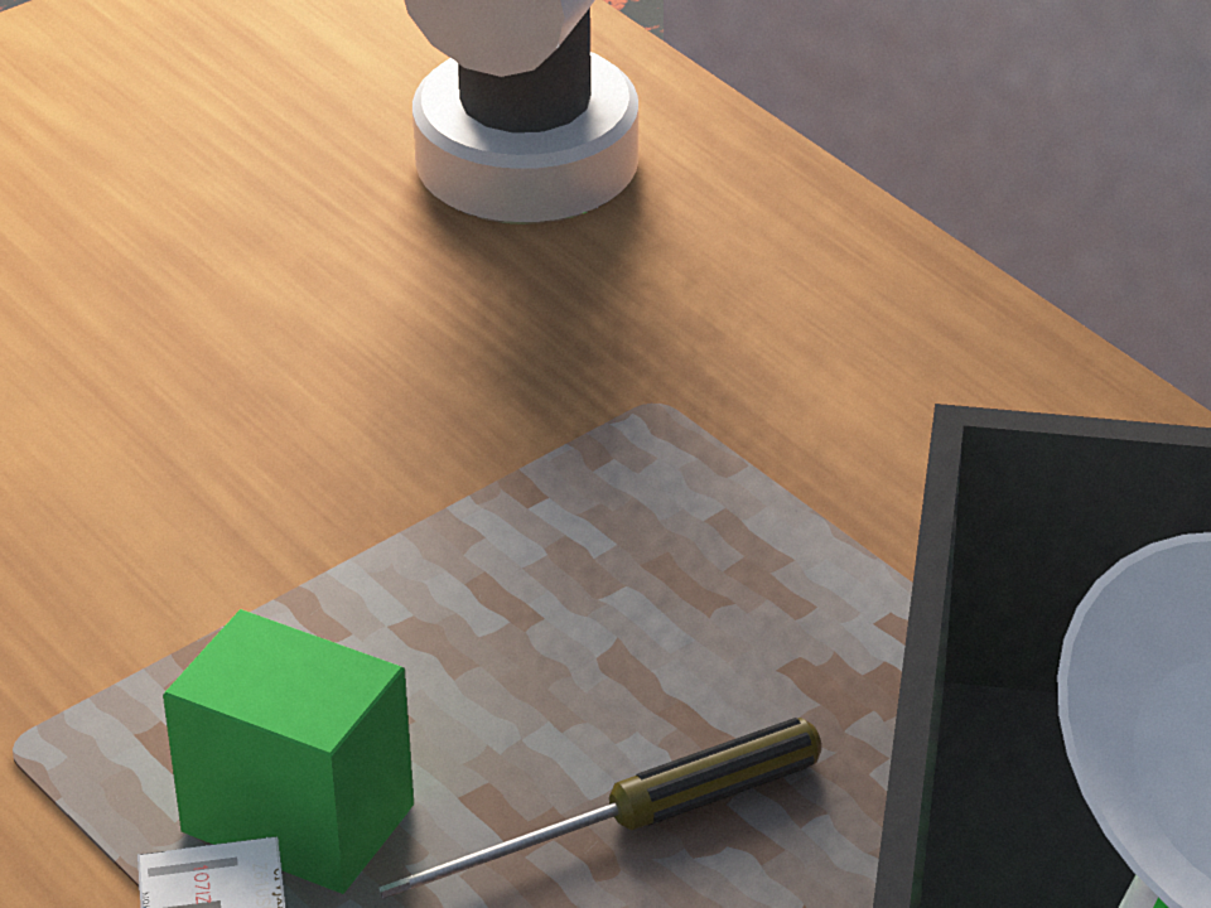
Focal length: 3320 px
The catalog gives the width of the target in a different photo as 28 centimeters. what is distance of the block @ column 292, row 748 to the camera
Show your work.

Actual span ≈ 9.3 cm
Opposite edges: (163, 700), (413, 796)
Span in the image = √((413 − 163)² + (796 − 700)²) = 268 px
Depth = focal length × actual span ÷ span in the image = 3320 × 9.3 ÷ 268 = 115.2 cm
